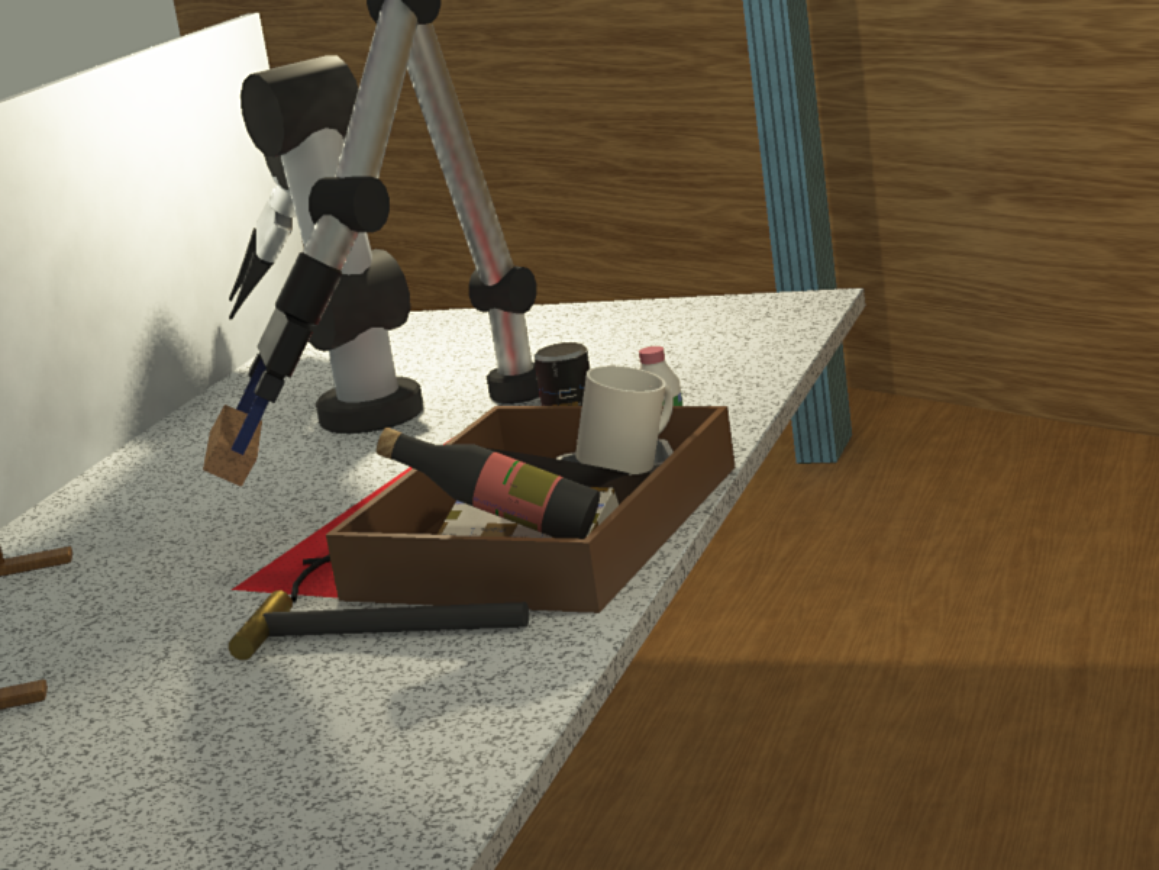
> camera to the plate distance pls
It's 2.11 m away.
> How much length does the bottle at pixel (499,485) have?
It comes to about 0.24 m.
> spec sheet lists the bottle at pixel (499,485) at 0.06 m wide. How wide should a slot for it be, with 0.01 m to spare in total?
That comes to 0.07 m.
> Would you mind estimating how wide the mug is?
0.09 m wide.
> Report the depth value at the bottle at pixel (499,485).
It's 2.08 m away.
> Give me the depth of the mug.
Depth: 2.21 m.
